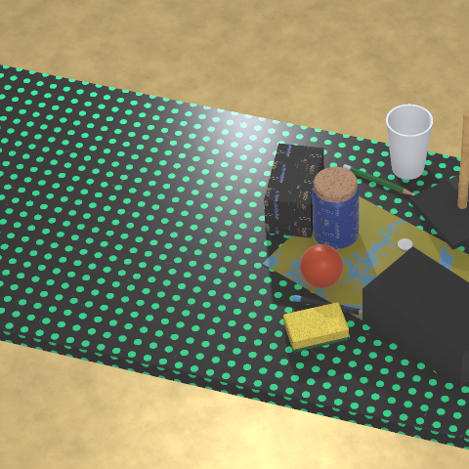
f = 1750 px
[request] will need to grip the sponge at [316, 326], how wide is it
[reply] 0.06 m.
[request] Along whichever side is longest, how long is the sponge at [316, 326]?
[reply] 0.09 m.
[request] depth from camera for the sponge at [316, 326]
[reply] 2.58 m.
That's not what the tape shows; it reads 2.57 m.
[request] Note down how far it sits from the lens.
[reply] 2.57 m.
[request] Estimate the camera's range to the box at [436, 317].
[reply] 2.52 m.
